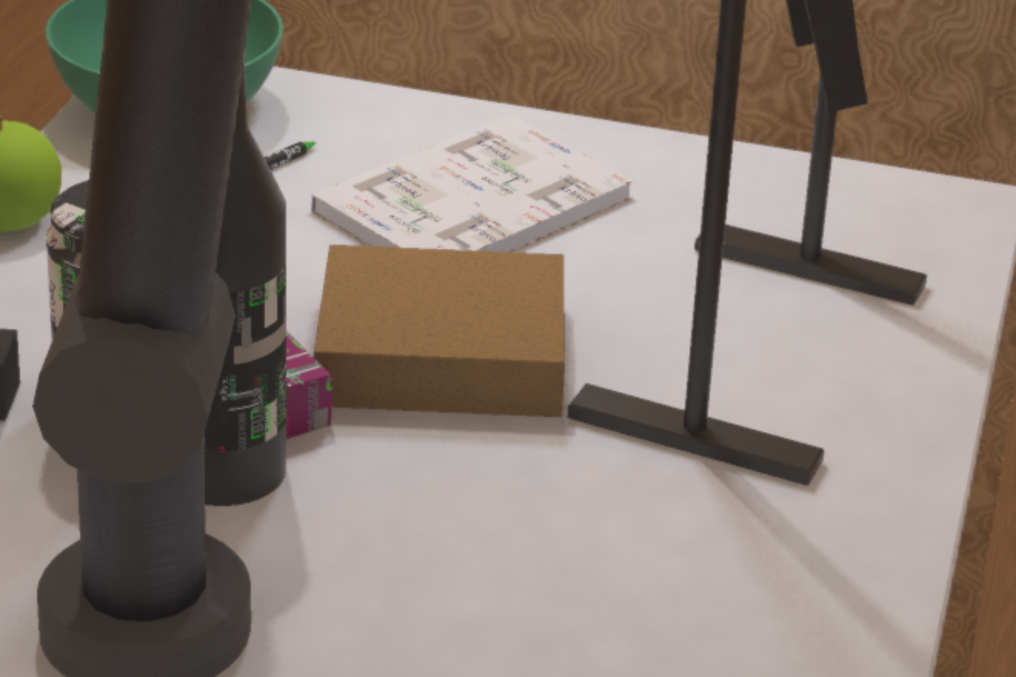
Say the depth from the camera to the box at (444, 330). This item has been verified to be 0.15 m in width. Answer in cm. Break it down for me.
Physical size ≈ 15.0 cm (as stated)
Opposite edges: (317, 325), (564, 335)
Apparent size = √((564 - 317)² + (335 - 325)²) = 247 px
Focal length ≈ 2590 px
Distance from the camera = focal length · physical size / apparent size = 2590 · 15.0 / 247 = 157.3 cm
